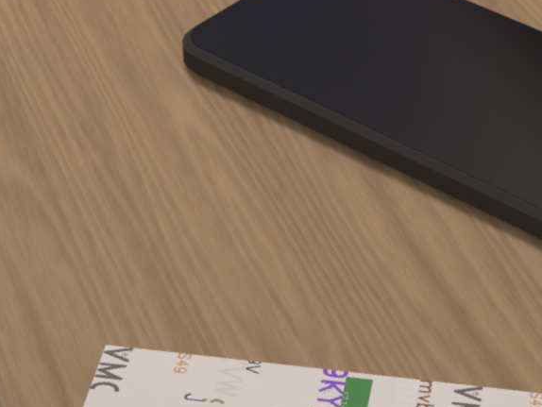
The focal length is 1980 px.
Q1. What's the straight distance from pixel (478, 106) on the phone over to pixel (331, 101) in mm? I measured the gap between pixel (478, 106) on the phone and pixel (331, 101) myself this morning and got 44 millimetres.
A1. 44

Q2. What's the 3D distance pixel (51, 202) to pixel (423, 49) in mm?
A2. 130

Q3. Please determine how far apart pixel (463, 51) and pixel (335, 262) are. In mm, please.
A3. 103

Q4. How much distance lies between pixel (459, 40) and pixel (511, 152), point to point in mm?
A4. 62

